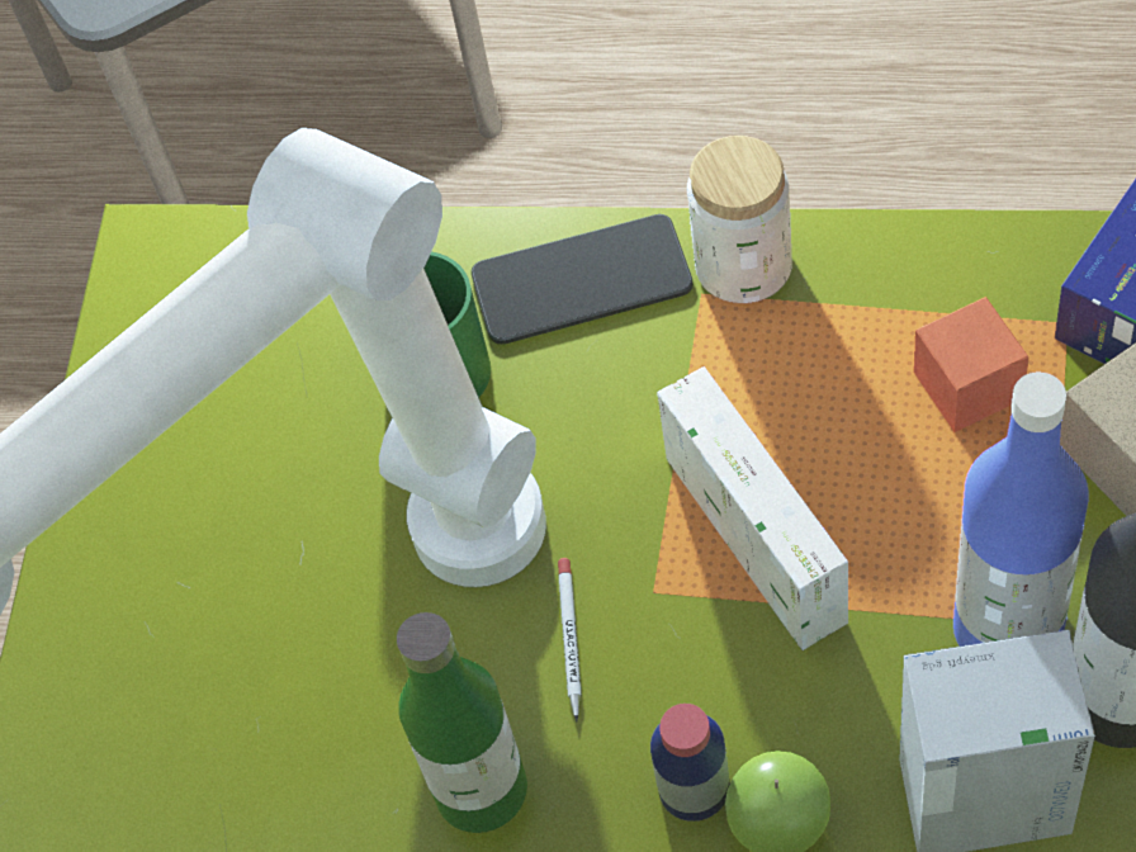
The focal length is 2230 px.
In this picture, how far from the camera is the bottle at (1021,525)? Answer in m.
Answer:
1.33
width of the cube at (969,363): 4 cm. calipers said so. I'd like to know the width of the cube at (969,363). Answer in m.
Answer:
0.04
